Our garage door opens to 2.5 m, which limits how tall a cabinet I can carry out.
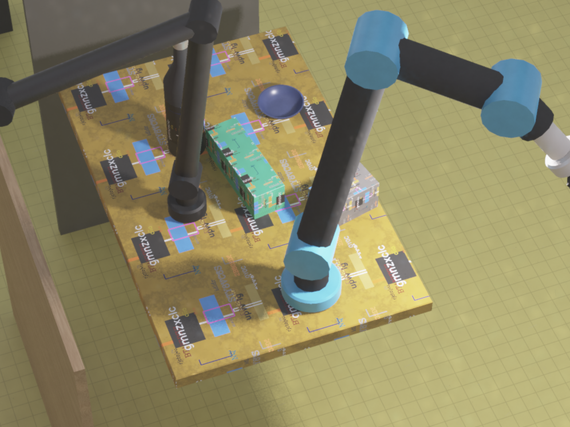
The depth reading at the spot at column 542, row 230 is 4.35 m.
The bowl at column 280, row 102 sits 3.63 m from the camera.
